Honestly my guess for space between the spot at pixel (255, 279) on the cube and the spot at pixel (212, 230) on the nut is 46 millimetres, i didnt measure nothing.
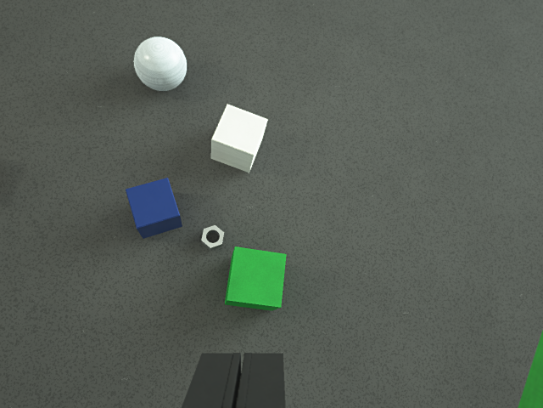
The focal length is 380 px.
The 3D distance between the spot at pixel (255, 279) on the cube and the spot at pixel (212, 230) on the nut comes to 60 millimetres.
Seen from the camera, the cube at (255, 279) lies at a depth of 262 millimetres.
